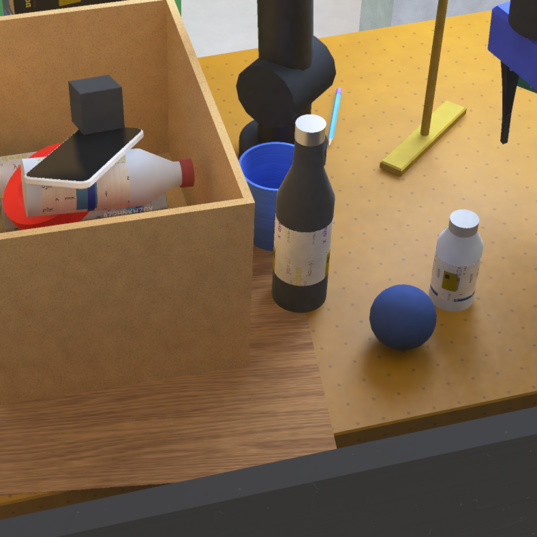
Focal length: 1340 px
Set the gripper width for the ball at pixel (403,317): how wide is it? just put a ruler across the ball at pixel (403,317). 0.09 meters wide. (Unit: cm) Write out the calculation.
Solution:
Physical span ≈ 9.0 cm, as given
There's nothing to calculate: the width is 9.0 cm.
